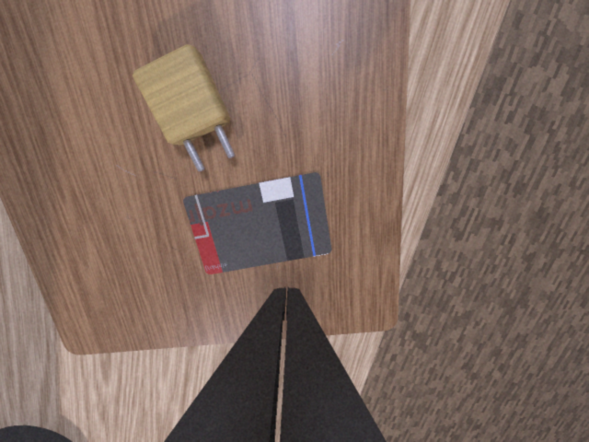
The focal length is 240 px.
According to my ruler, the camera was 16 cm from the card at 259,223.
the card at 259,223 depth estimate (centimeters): 16
